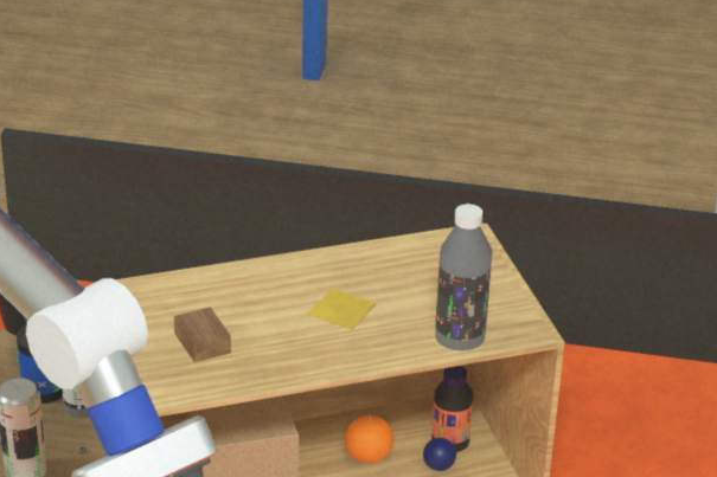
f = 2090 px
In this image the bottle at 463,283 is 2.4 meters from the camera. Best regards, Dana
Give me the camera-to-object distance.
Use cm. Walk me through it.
Depth = 240.0 cm (your figure)
There's nothing to calculate: the depth is 240.0 cm.
